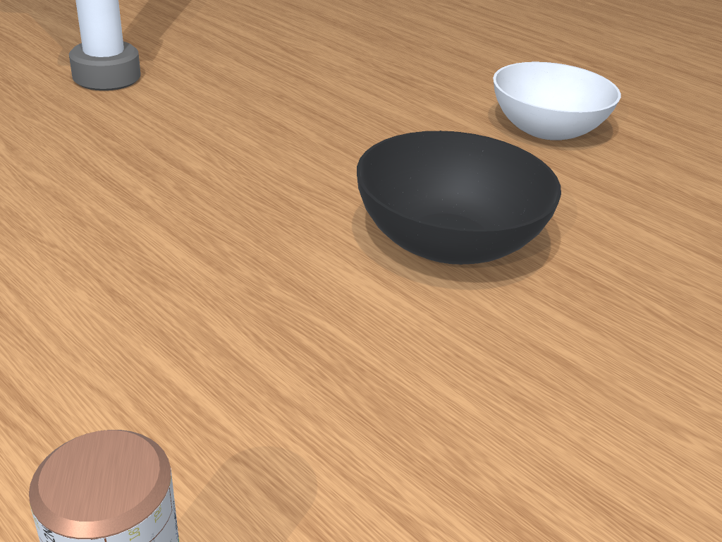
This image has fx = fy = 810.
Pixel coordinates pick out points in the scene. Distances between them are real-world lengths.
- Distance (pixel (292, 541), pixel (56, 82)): 683mm
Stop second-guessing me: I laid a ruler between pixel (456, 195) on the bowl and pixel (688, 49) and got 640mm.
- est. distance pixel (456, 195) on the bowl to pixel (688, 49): 640mm
